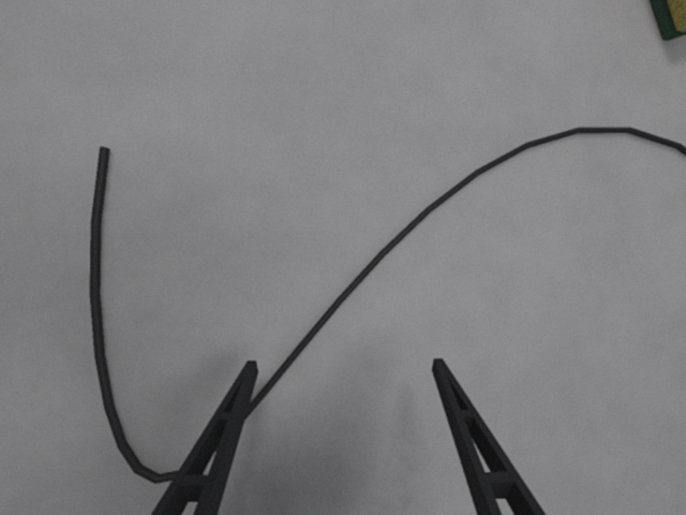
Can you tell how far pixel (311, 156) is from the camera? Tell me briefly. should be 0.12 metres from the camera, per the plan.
It's about 0.129 metres away.
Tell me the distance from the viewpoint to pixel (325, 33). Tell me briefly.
That's 0.131 metres.
